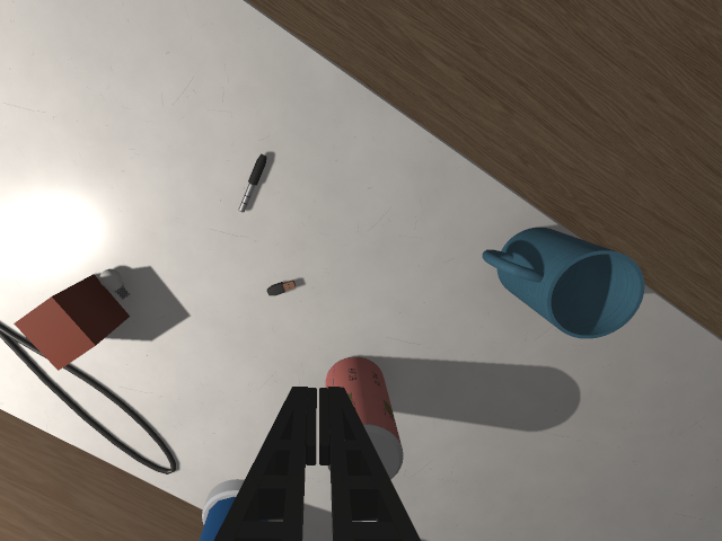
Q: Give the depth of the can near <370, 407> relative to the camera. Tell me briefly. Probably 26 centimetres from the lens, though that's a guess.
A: The can near <370, 407> is at a depth of 36 centimetres.
